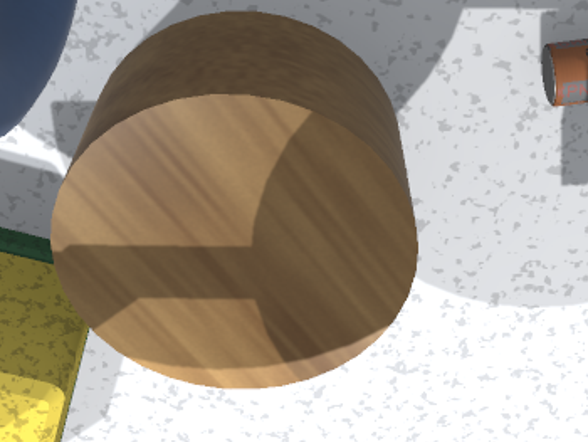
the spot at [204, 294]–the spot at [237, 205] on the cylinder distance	0.018 meters
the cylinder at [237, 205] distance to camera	0.134 meters
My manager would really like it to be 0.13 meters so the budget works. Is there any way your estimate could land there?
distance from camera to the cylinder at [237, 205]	0.134 meters
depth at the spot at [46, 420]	0.15 meters
